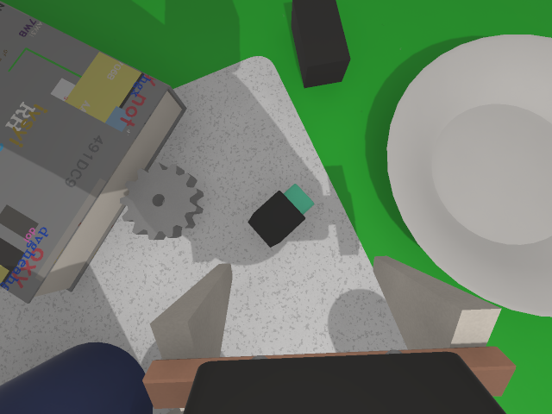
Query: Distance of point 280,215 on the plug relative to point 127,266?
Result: Straight line: 0.1 m.
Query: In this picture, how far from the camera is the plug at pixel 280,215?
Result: Approximately 0.118 m.
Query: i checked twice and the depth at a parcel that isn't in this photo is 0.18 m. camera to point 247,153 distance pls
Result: I'd say 0.137 m.
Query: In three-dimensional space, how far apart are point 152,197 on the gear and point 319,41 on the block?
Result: Estimated: 0.138 m.
